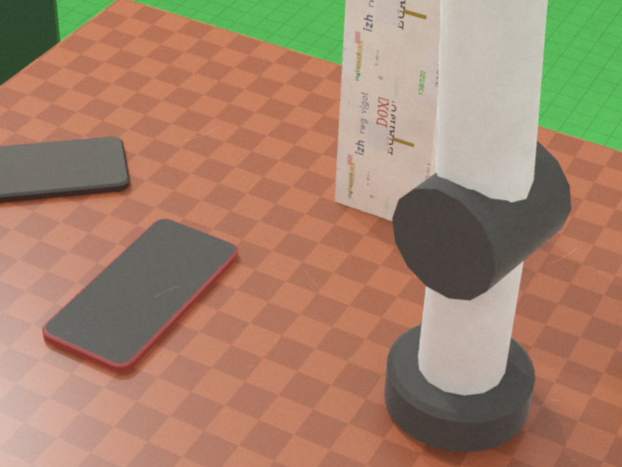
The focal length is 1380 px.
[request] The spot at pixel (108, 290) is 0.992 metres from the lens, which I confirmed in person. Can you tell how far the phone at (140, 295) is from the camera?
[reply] 0.989 metres
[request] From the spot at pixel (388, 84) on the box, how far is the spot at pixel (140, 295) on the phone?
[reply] 0.235 metres
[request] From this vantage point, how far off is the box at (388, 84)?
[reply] 1.008 metres
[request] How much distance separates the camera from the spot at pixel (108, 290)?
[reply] 0.992 metres
